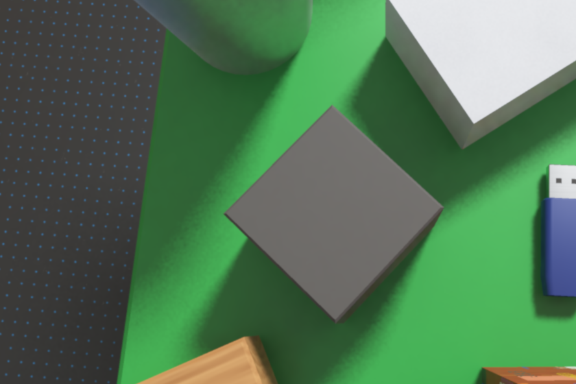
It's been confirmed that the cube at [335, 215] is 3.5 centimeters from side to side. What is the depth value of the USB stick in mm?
184 mm

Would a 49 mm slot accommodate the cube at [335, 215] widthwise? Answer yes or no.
Yes

